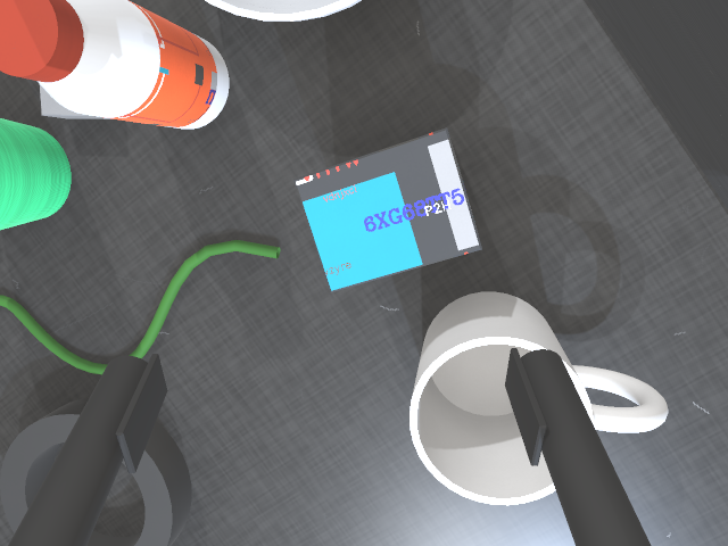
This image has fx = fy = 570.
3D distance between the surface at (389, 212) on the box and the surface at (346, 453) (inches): 6.5
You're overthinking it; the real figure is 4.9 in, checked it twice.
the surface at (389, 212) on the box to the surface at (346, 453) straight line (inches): 4.9
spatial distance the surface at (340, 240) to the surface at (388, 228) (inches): 0.6
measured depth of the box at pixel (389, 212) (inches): 6.4
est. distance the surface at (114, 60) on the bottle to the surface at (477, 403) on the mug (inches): 6.8
